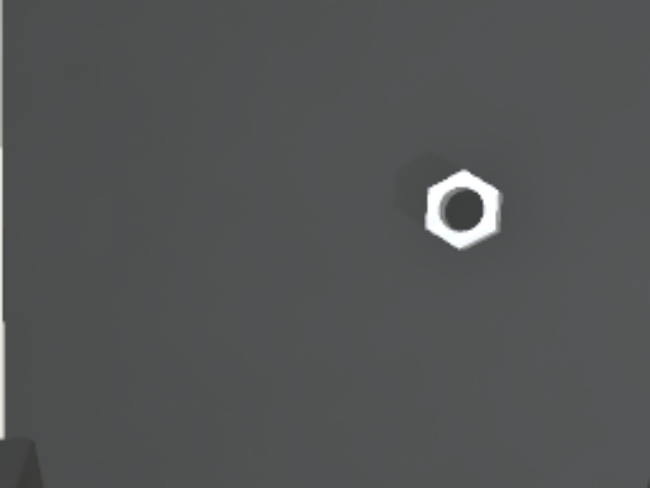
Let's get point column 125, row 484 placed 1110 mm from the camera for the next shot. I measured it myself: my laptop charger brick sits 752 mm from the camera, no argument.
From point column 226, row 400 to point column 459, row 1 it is 189 mm.
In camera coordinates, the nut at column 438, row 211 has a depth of 344 mm.
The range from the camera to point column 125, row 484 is 396 mm.
